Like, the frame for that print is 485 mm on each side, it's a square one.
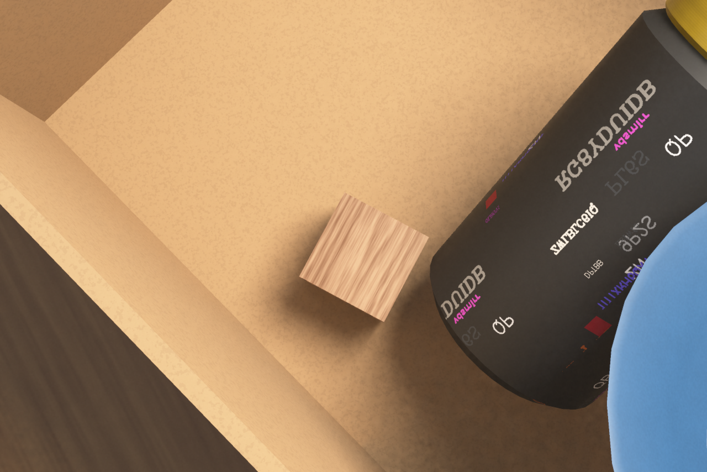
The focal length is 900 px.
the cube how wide 37 mm.
